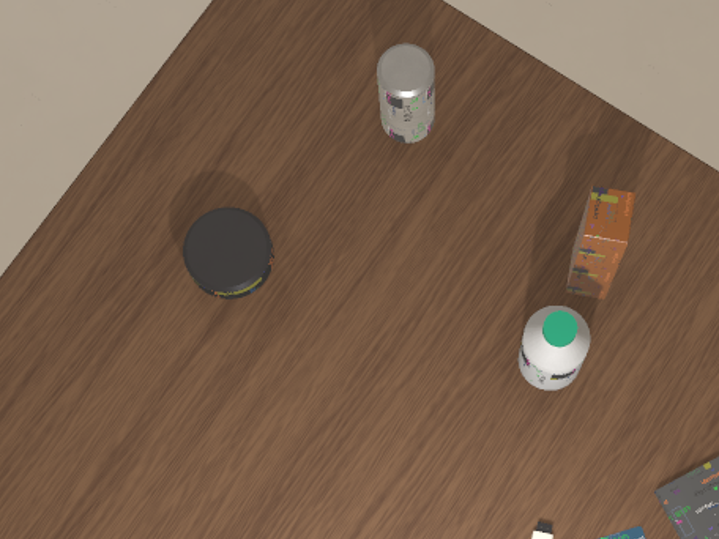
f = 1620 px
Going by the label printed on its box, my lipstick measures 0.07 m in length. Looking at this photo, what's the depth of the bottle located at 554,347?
The camera is 1.43 m from the bottle located at 554,347.
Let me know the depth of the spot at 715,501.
1.49 m or so.
